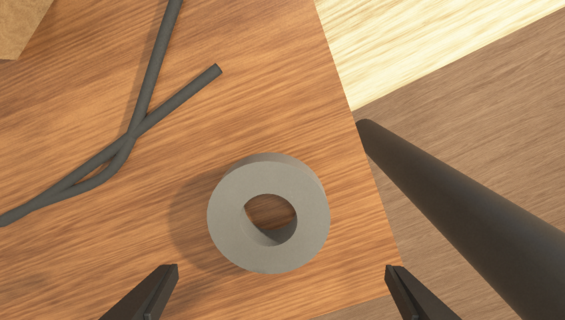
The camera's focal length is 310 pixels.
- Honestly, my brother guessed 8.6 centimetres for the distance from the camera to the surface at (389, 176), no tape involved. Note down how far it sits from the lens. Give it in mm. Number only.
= 650
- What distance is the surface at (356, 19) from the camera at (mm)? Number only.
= 159
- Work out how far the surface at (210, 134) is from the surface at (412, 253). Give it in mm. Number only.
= 1172
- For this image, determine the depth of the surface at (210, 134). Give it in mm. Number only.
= 176
